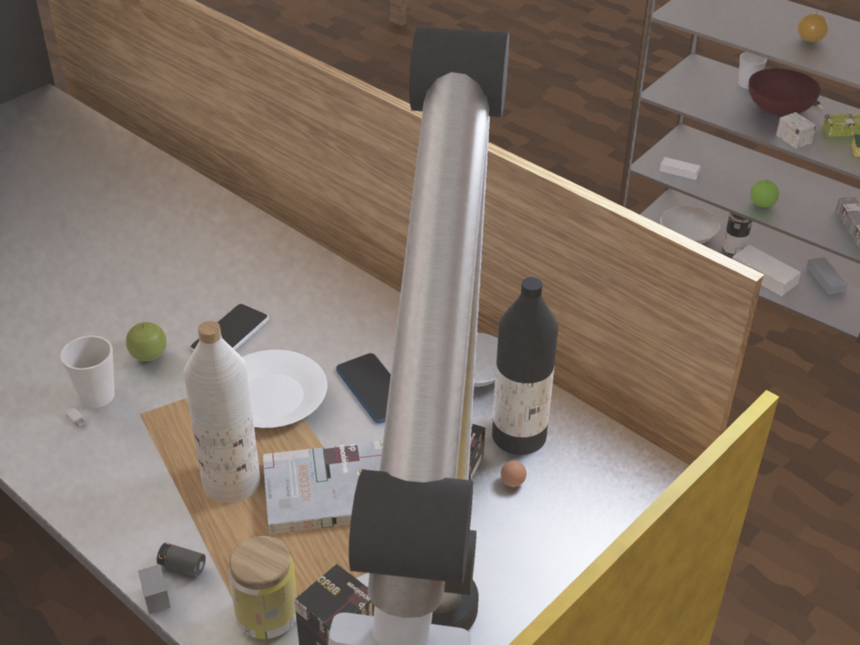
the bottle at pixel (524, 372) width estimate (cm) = 9
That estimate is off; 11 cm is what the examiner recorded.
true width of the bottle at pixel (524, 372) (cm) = 11
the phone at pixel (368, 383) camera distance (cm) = 254
